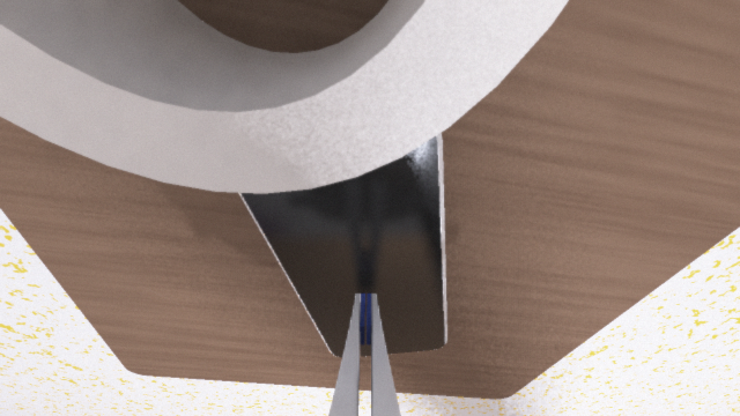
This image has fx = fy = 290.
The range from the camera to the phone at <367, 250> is 5 inches.
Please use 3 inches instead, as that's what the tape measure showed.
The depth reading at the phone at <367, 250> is 3 inches.
